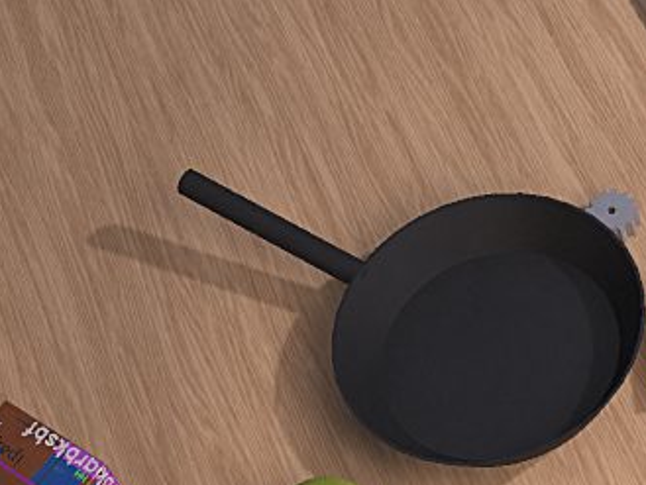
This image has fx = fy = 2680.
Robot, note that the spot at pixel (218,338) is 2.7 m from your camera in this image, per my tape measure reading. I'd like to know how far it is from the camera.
2.7 m
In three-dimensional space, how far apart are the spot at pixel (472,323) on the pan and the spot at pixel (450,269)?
0.07 m
